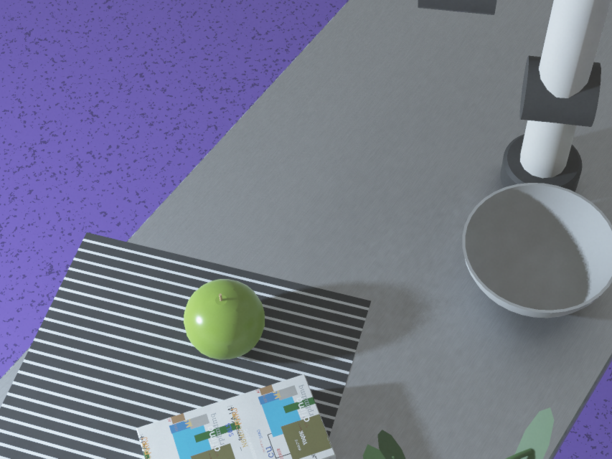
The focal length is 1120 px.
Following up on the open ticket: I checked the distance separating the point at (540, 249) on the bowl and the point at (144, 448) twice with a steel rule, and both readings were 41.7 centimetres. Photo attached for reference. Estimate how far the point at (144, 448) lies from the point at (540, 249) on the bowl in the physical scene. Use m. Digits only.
0.417

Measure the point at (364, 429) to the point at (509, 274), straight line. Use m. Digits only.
0.21

